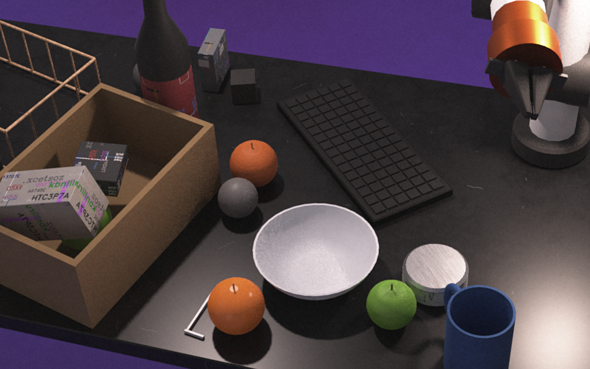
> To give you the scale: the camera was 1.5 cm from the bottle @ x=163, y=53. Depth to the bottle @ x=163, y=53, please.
About 1.5 m, going by the photo. Is 1.5 cm a typo?
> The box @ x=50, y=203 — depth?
1.36 m.
